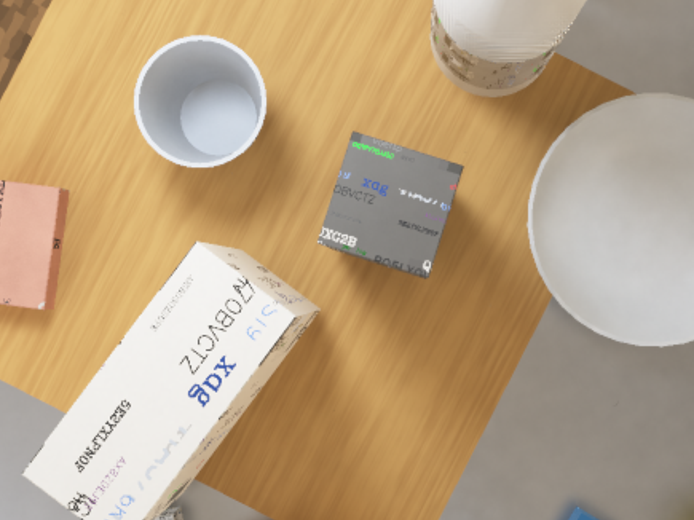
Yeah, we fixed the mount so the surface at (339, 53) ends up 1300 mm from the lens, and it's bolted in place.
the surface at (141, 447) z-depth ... 1025 mm.
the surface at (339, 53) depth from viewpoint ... 1300 mm.
